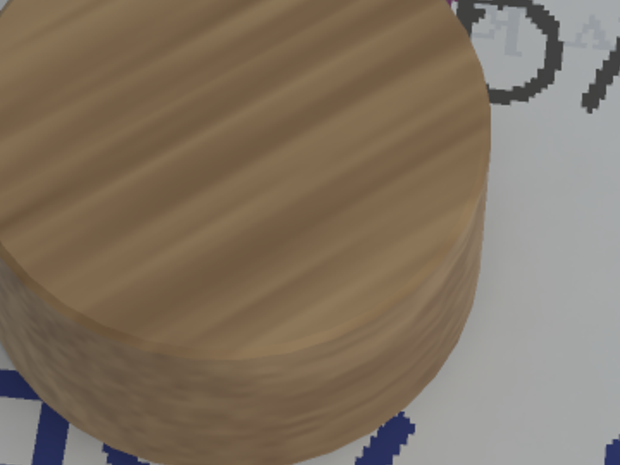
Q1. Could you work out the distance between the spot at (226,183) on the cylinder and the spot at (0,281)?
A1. about 2.6 centimeters

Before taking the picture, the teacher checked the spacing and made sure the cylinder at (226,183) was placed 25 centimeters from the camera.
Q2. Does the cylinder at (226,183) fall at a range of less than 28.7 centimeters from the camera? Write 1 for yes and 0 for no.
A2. 1

